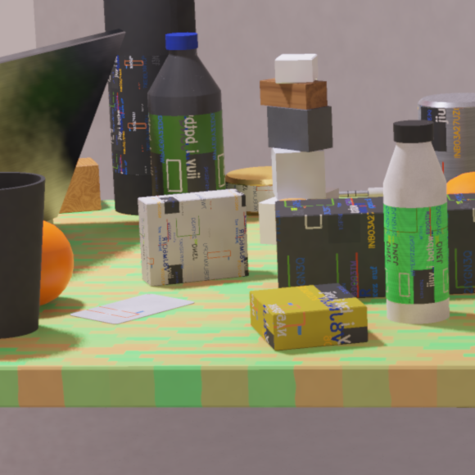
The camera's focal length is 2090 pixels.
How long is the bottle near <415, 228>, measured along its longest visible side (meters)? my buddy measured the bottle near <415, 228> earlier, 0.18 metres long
0.18 metres.
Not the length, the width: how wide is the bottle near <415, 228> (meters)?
Approx. 0.05 metres.
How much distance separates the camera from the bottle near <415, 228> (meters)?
Approx. 1.83 metres.
